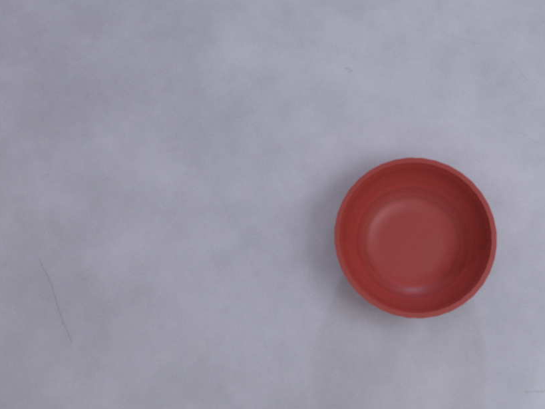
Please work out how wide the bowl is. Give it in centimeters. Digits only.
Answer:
9.4
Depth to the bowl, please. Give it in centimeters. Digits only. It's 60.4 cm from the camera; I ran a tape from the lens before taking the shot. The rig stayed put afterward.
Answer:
60.4
